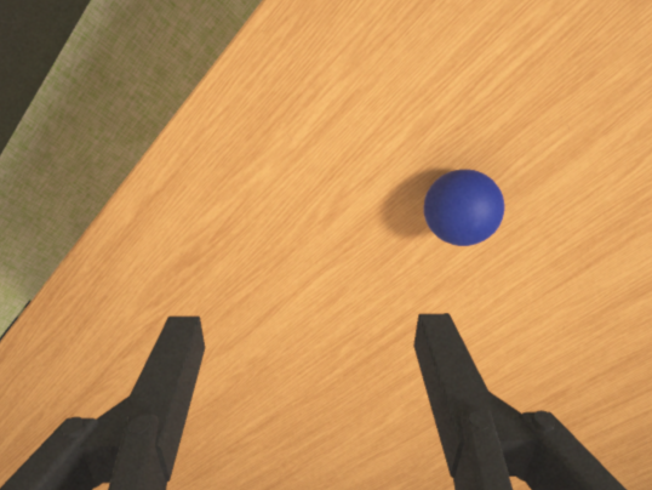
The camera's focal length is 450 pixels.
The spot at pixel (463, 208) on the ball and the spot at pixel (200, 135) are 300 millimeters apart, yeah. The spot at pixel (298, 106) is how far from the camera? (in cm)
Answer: 48.3cm
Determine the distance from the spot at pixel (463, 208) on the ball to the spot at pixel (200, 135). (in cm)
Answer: 30cm
